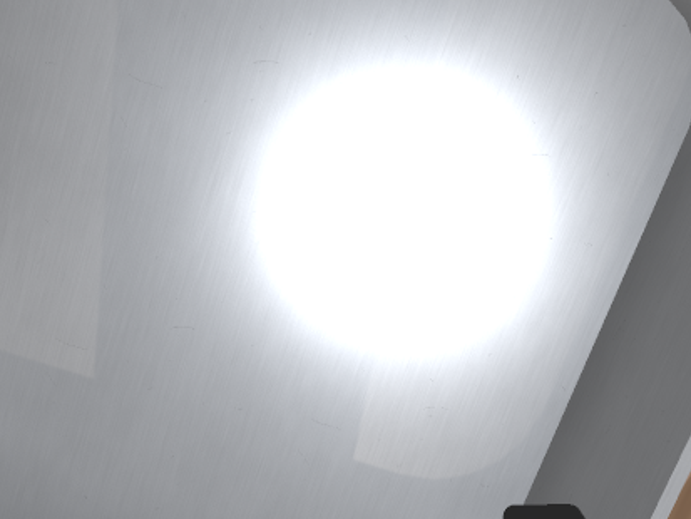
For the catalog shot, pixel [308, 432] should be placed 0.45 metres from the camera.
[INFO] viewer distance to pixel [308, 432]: 0.33 metres.
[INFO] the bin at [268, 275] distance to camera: 0.32 metres.
